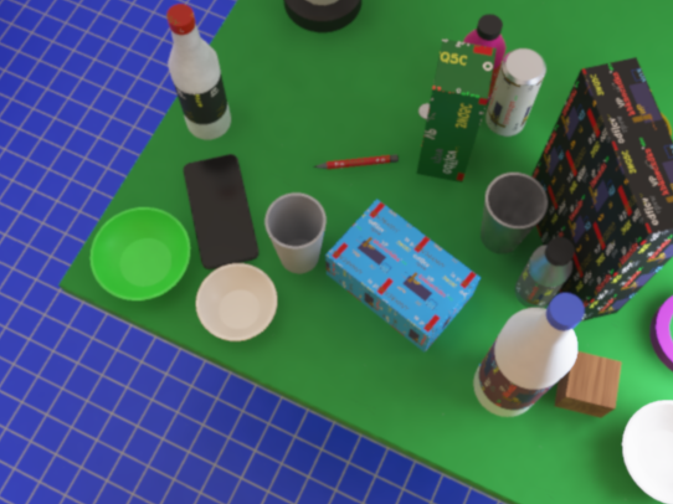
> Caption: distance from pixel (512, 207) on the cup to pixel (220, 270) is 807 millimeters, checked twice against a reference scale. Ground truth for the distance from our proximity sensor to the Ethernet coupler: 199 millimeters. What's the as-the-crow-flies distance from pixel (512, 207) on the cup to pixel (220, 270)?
The distance from pixel (512, 207) on the cup to pixel (220, 270) is 807 millimeters.
